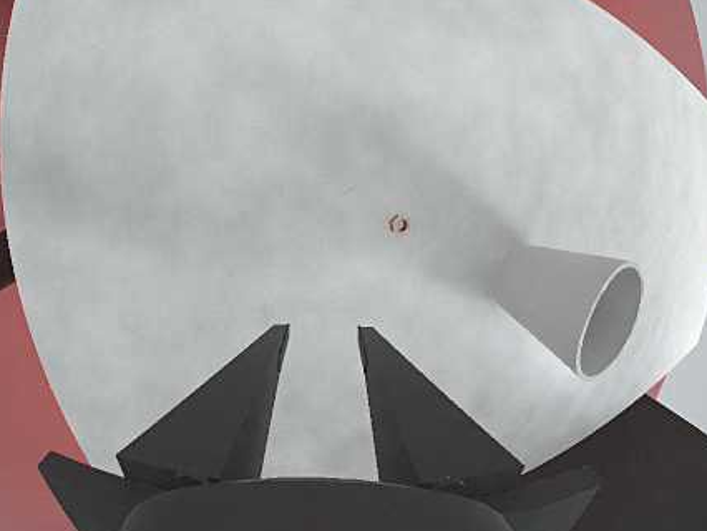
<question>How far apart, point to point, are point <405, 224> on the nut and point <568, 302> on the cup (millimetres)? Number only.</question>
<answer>97</answer>
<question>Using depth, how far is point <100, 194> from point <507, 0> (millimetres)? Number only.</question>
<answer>278</answer>
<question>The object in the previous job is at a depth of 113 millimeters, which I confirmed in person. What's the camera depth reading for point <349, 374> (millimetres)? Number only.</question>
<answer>202</answer>
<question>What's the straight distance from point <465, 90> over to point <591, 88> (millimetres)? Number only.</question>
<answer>140</answer>
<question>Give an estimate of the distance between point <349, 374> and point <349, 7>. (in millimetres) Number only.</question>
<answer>213</answer>
